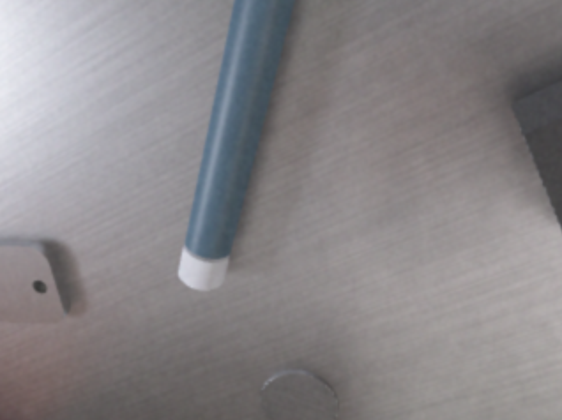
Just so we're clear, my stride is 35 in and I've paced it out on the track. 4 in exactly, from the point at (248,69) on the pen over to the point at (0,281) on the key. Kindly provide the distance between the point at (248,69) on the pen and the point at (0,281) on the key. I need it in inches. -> 4 in
